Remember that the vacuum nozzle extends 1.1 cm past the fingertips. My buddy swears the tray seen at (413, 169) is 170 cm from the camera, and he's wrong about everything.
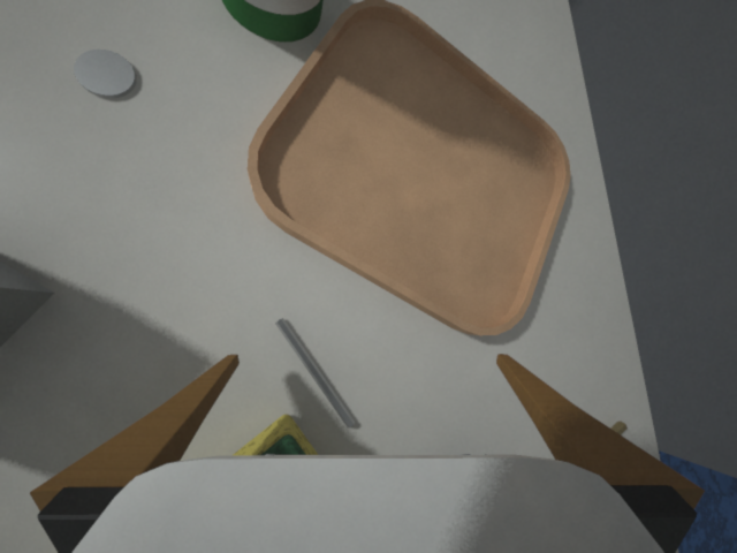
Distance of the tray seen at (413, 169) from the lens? approx. 16.3 cm
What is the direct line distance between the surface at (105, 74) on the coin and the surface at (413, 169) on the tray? approx. 14.6 cm
